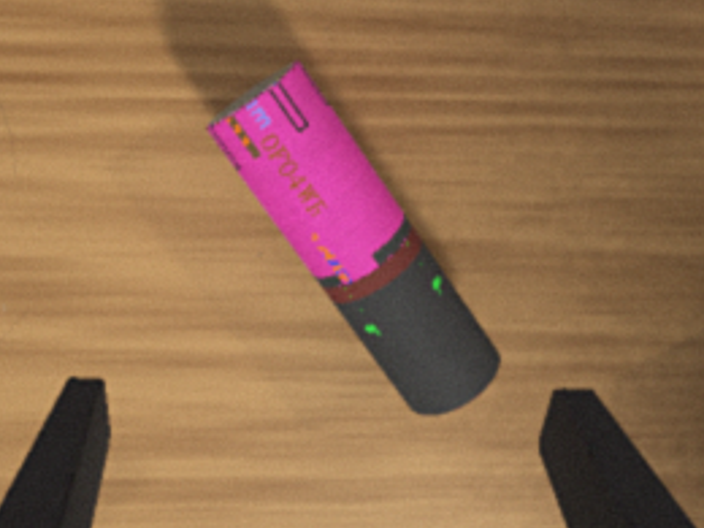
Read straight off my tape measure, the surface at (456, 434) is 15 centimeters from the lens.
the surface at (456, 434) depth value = 15 centimeters.
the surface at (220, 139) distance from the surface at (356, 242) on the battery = 2.6 centimeters.
